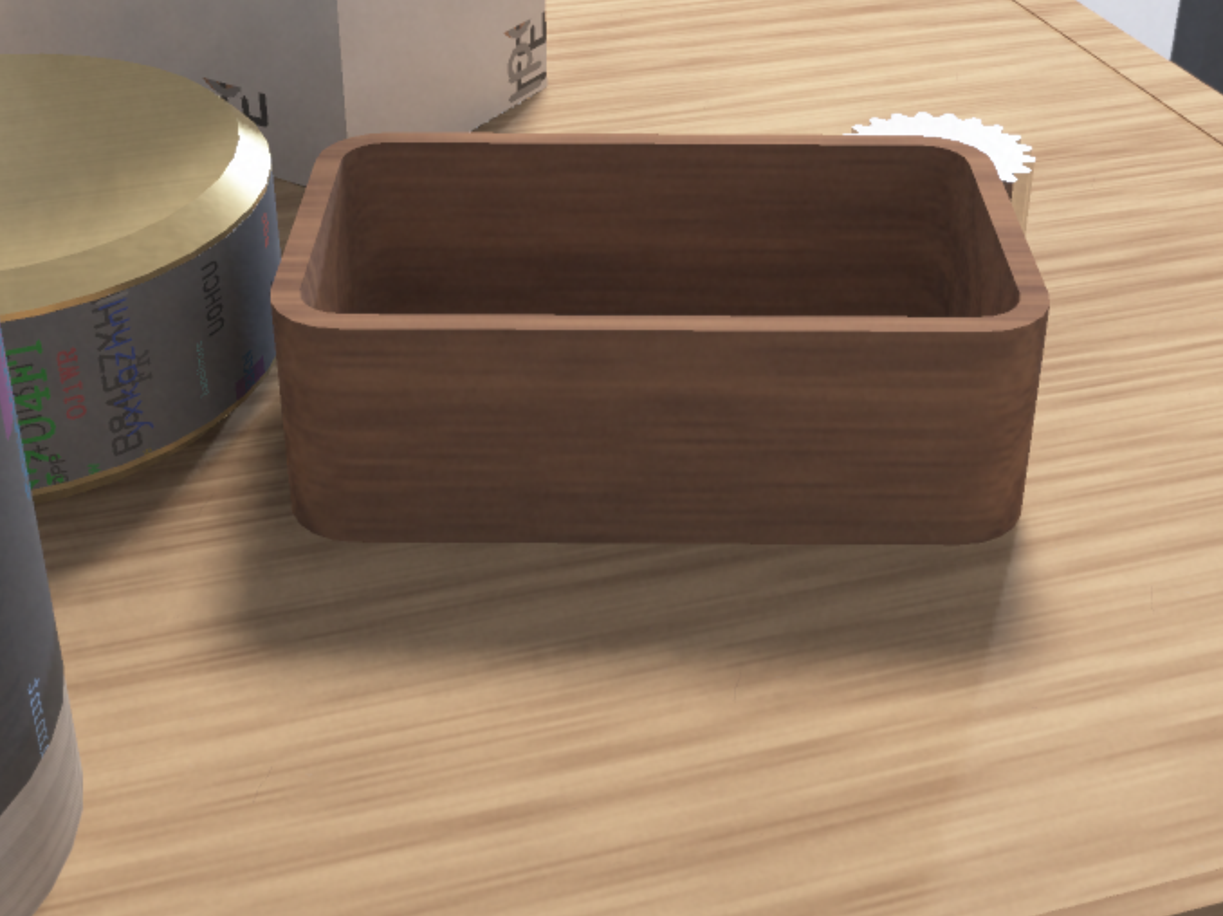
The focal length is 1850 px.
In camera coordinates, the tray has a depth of 22.7 cm.
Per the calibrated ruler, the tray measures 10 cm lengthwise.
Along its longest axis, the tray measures 10 cm.
